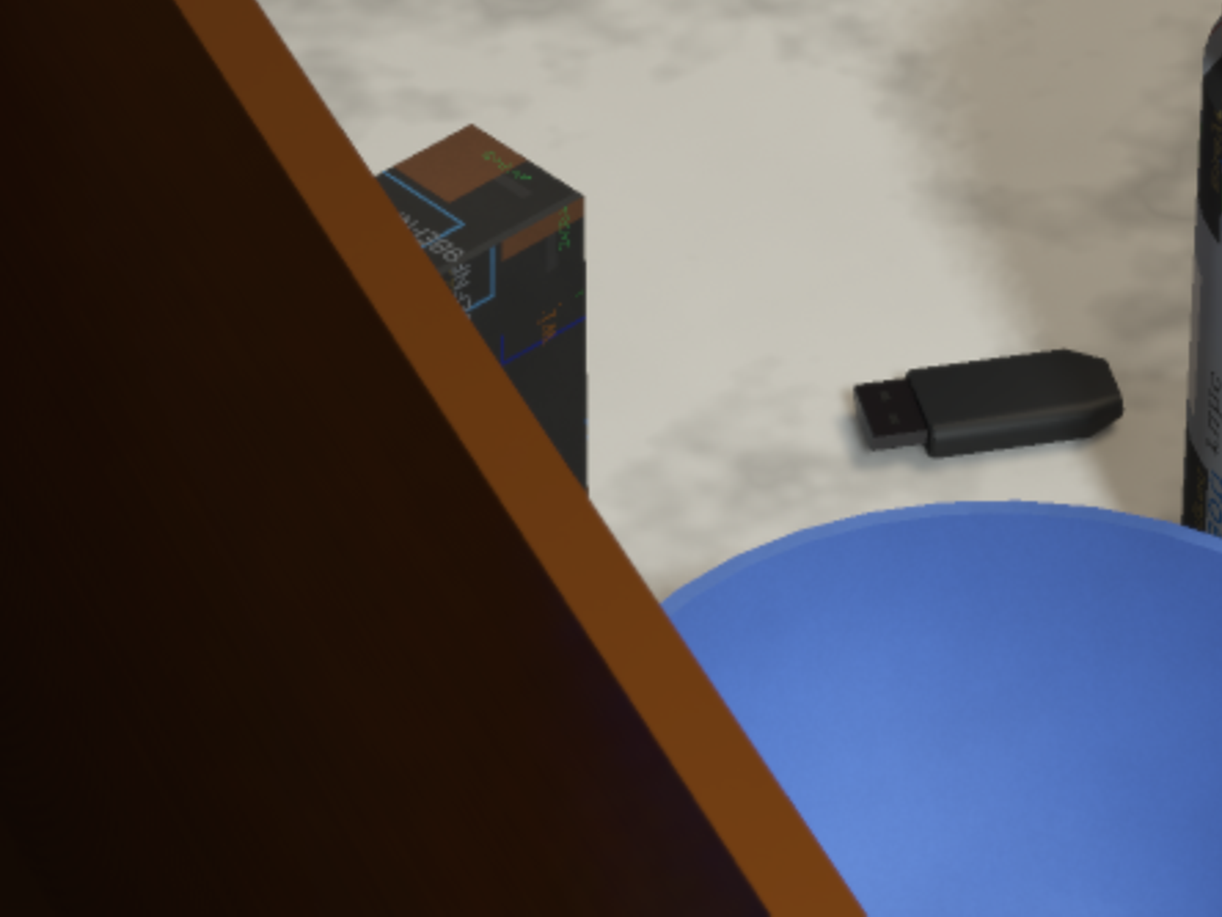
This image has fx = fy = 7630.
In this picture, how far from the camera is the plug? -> 1.22 metres.
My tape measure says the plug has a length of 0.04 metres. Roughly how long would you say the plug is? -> 0.04 metres.
